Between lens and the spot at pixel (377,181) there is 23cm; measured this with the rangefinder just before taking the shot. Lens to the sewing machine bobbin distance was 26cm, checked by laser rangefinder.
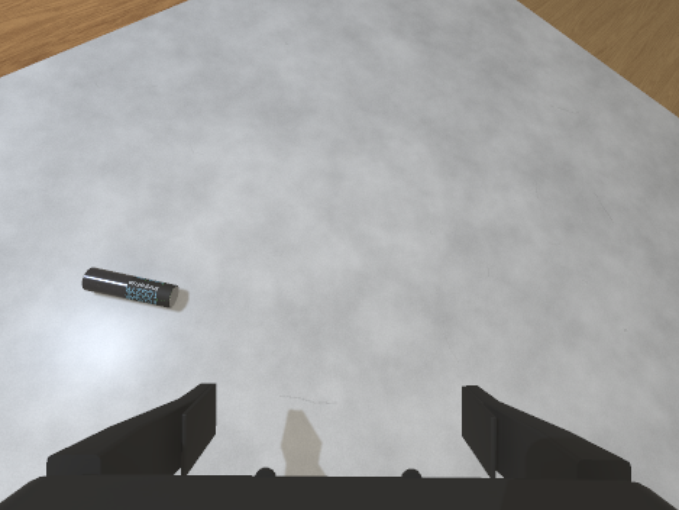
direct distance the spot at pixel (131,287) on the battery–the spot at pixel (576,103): 36cm.
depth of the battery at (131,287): 17cm.
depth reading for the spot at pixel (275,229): 20cm.
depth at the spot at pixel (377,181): 23cm.
